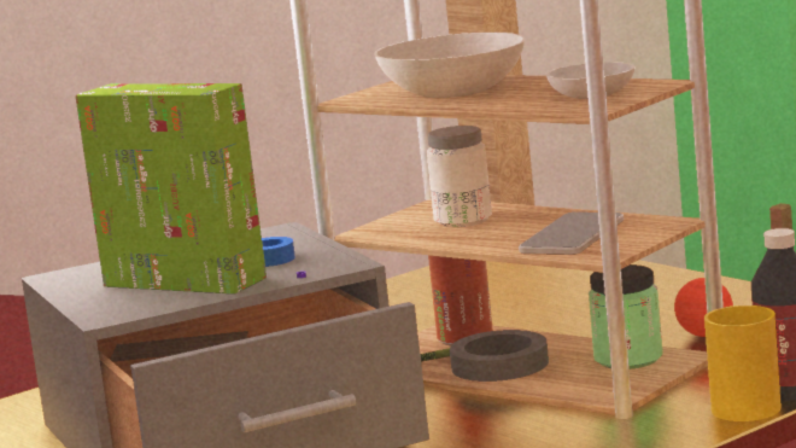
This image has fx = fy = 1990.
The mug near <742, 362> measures 7 cm across.
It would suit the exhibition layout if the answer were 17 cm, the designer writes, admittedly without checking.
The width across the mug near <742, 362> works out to 7 cm.
